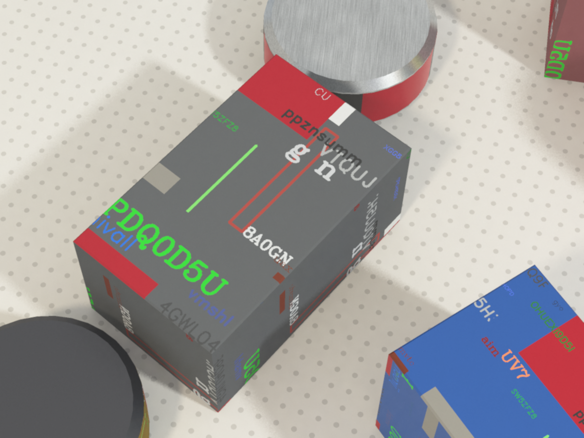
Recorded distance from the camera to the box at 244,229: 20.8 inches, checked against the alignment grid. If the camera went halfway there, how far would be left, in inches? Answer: 10.4
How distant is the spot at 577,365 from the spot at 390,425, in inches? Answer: 3.5
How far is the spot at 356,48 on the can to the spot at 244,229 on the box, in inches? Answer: 5.1
